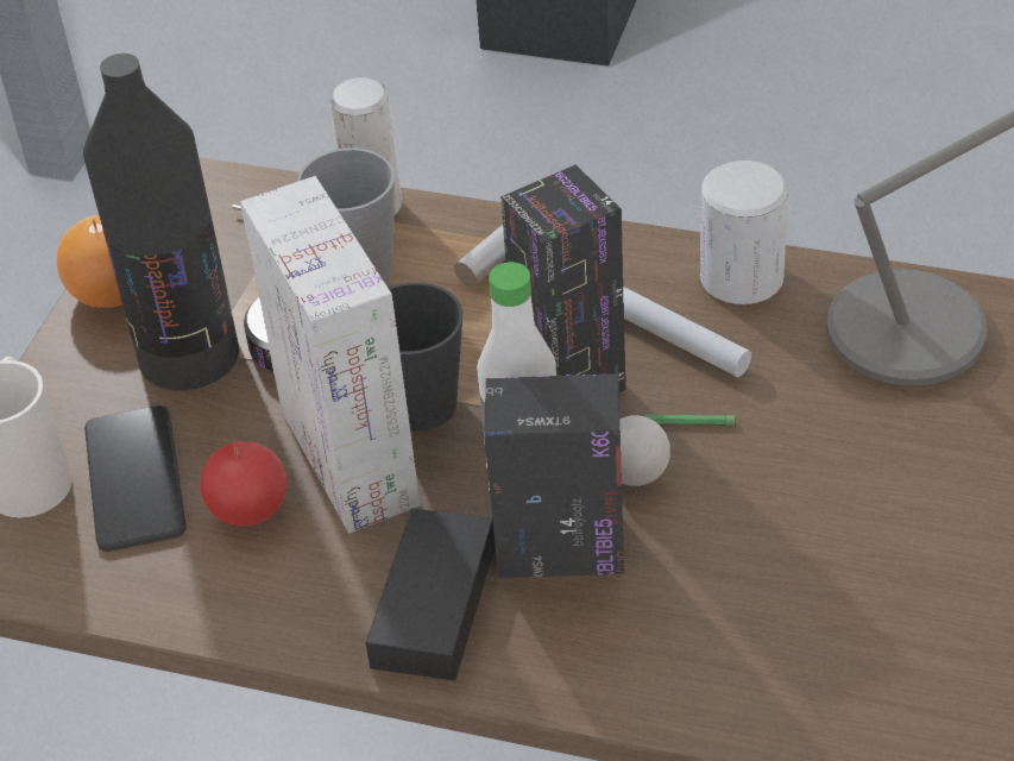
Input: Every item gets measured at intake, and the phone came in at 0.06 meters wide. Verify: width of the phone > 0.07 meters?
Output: no
